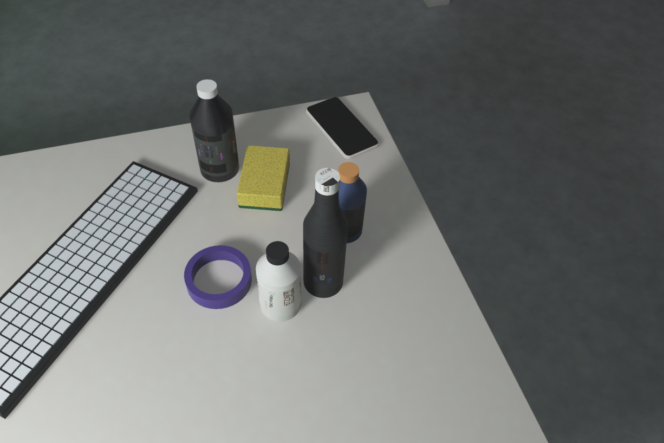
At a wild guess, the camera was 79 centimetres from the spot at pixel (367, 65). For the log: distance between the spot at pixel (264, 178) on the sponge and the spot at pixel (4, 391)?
About 47.5 centimetres

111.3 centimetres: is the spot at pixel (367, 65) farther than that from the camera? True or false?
True

